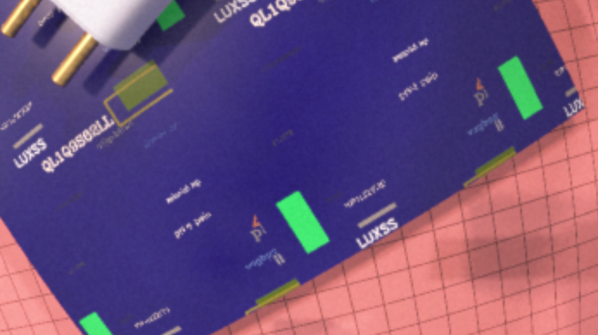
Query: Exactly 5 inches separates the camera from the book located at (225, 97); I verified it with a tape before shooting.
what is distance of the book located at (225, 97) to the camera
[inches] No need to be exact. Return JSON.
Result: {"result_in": 5}
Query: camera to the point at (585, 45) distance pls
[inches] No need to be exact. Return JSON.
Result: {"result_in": 6}
